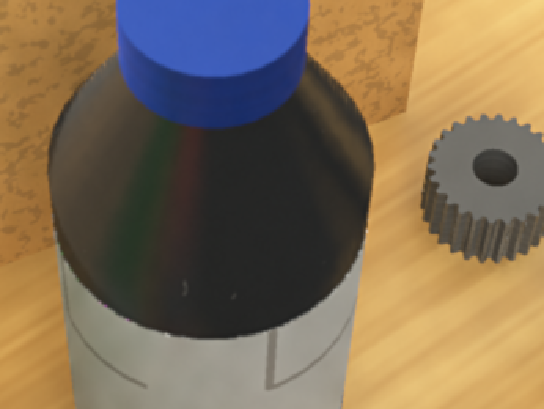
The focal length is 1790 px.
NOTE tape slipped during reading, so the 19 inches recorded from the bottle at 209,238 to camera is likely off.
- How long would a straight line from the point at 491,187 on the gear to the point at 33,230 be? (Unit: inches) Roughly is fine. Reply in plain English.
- About 4 inches, straight-line.
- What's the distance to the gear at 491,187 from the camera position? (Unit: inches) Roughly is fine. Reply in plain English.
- Looks like 16 inches.
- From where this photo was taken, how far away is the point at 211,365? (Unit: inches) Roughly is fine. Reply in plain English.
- The camera is 12 inches from the point at 211,365.
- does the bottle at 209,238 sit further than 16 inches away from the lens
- no
